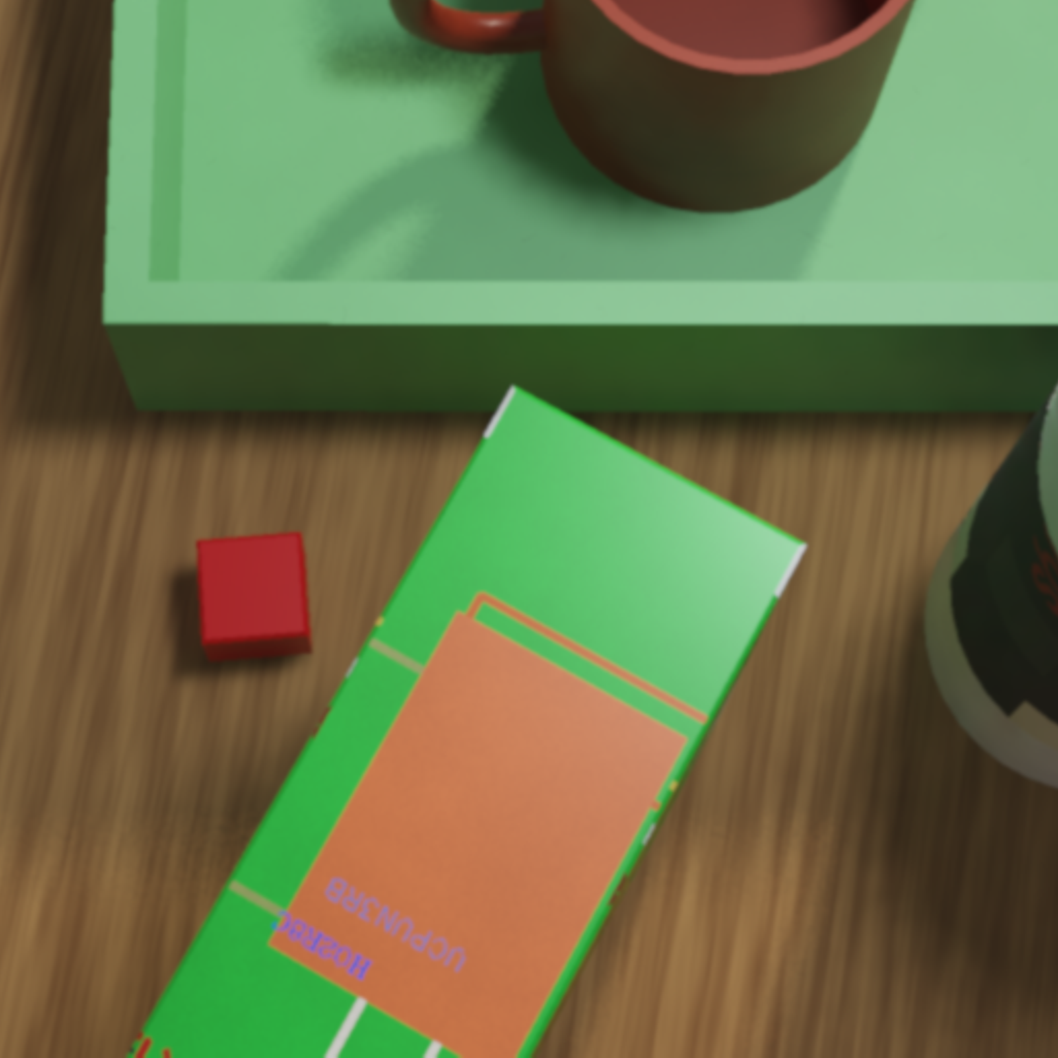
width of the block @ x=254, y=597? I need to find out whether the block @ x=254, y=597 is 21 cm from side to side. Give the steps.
Distance from the camera ≈ 71.1 cm
Opposite edges: (201, 601), (308, 592)
Size in pixels = √((308 - 201)² + (601 - 592)²) = 107 px
Focal length ≈ 3130 px
Physical size = distance from the camera · size in pixels / focal length = 71.1 · 107 / 3130 = 2.4 cm
